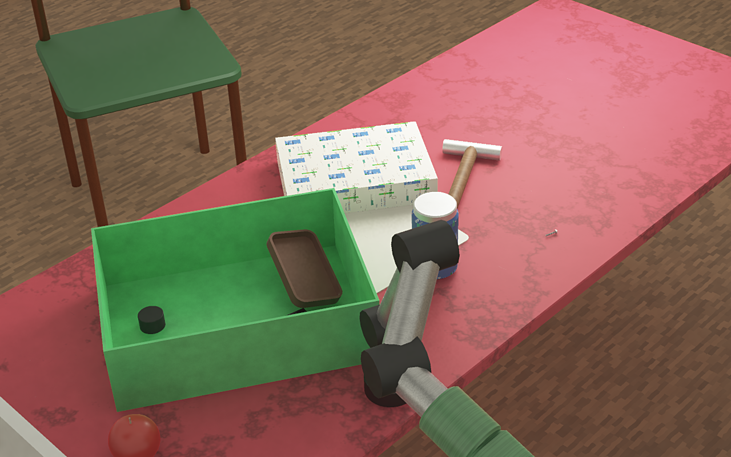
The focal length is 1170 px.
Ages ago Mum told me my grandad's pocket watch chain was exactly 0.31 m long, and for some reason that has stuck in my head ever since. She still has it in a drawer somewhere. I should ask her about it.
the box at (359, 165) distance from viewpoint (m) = 2.11
